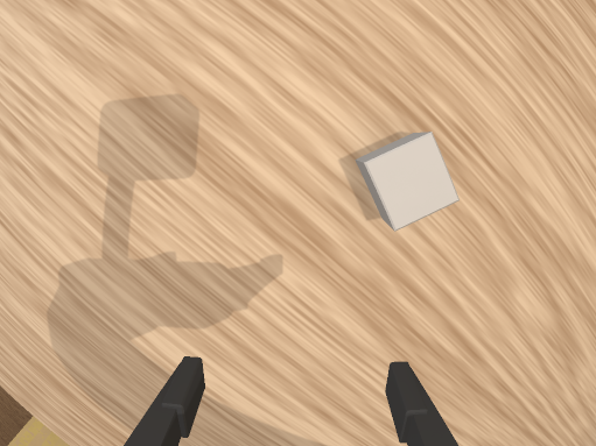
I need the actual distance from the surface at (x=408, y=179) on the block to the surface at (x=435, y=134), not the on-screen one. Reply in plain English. The straight-line distance between the surface at (x=408, y=179) on the block and the surface at (x=435, y=134) is 0.061 m.
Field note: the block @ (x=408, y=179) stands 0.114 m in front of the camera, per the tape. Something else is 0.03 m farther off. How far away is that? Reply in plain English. Going by the figure you gave, it's 0.144 m.
